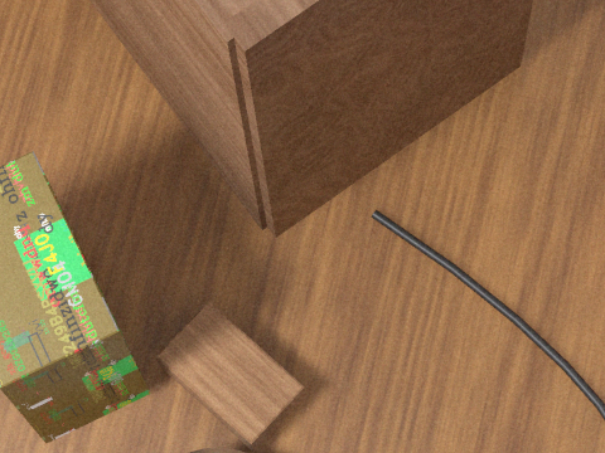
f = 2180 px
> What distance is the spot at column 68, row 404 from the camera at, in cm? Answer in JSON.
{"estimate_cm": 110.5}
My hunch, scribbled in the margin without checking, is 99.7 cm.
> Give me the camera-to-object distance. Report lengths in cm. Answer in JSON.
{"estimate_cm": 110.5}
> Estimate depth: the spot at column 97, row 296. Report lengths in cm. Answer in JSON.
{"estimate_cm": 102.6}
